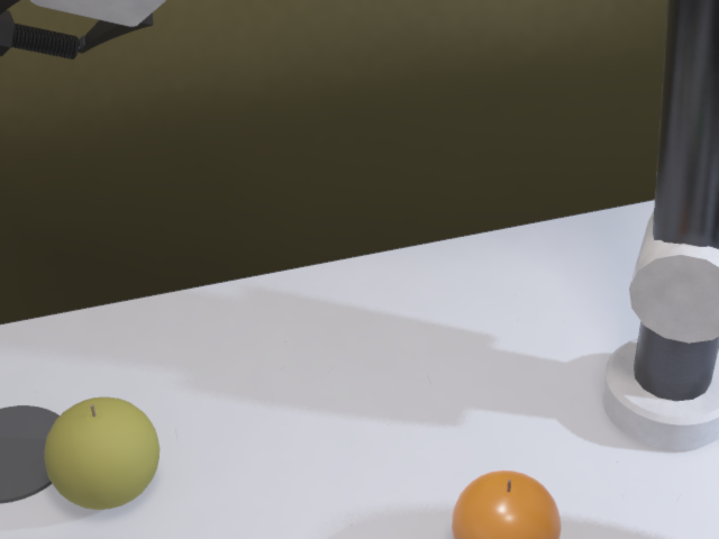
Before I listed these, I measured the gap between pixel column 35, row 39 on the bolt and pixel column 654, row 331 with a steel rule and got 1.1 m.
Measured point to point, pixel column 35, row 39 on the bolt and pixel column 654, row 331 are 1.1 m apart.
